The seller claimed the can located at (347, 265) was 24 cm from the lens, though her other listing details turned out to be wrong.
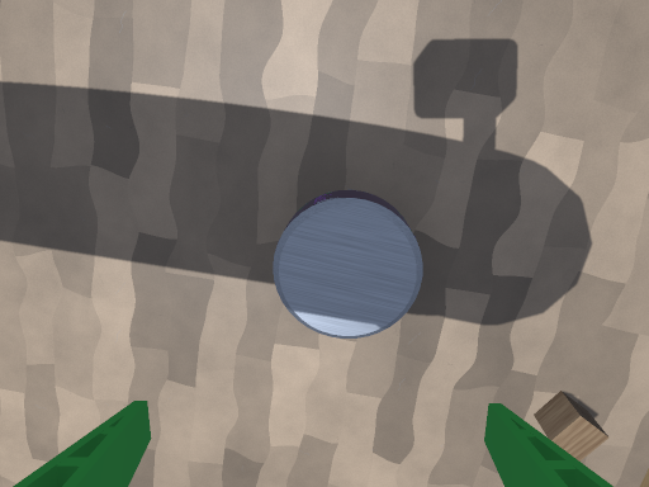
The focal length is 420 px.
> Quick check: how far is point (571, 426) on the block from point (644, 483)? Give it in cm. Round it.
120 cm
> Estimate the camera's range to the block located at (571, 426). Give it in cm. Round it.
27 cm
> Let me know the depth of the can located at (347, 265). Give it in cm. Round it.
23 cm
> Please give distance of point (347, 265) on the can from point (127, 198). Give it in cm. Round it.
15 cm
